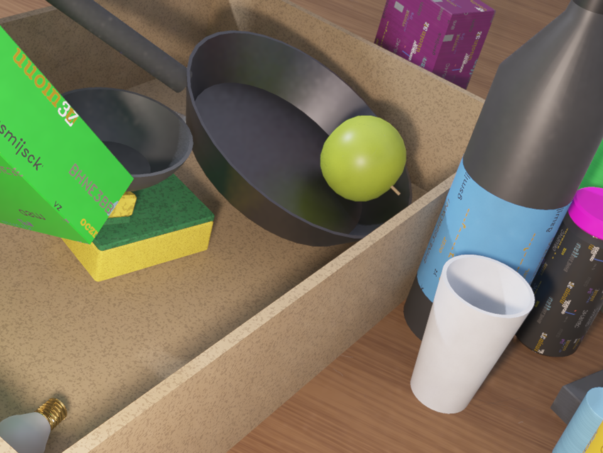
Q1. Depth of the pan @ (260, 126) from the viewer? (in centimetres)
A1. approx. 83.9 cm

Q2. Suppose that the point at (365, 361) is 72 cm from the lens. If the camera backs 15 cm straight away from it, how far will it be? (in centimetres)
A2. 87 cm

